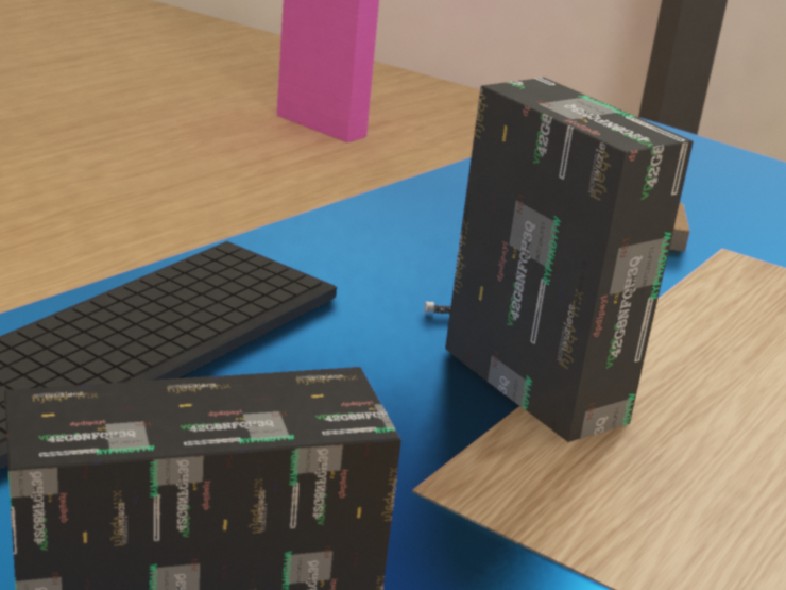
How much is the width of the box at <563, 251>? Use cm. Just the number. 15.8
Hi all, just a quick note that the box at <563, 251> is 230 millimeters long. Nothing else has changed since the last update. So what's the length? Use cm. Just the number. 23
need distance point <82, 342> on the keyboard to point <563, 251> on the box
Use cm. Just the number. 36.6
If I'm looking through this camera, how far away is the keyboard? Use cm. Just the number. 94.4
